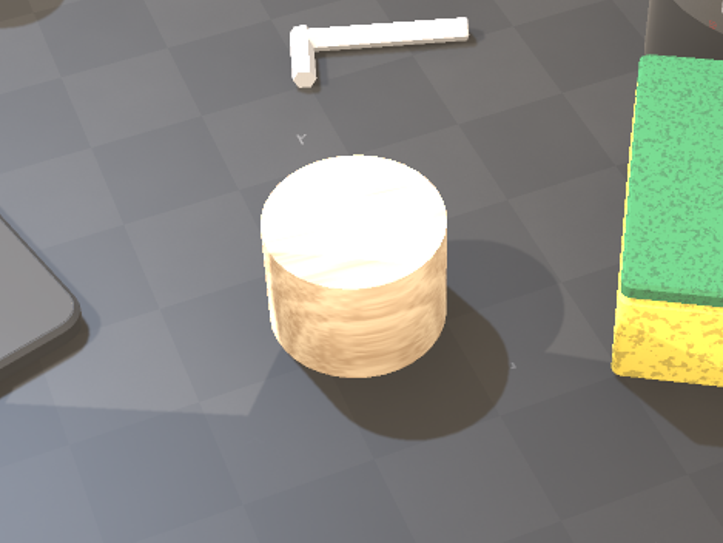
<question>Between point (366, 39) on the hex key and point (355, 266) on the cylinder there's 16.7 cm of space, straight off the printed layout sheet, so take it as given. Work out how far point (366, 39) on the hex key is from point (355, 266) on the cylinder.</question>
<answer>16.7 cm</answer>
